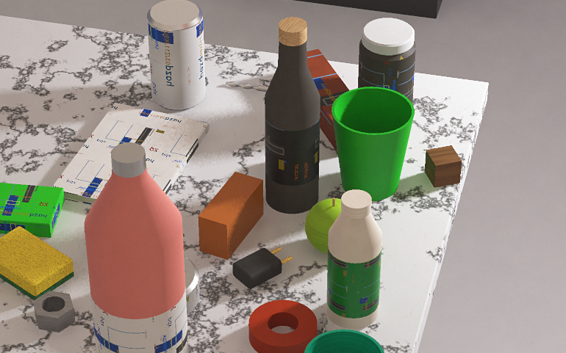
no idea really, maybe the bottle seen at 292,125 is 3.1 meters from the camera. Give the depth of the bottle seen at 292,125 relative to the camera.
Somewhere near 1.82 meters.
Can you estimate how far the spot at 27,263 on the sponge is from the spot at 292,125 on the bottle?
Just about 0.32 meters.
